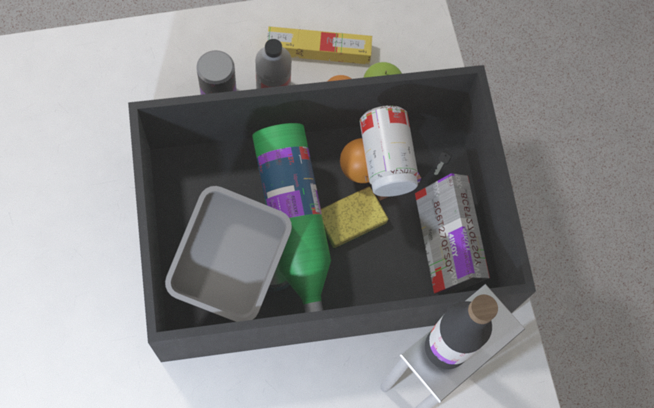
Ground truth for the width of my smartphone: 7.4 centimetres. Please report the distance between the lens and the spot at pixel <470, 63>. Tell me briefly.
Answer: Approximately 246 centimetres.
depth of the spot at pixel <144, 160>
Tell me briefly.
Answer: Its depth is about 149.2 centimetres.
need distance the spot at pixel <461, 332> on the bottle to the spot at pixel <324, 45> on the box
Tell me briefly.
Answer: It's about 78.9 centimetres.
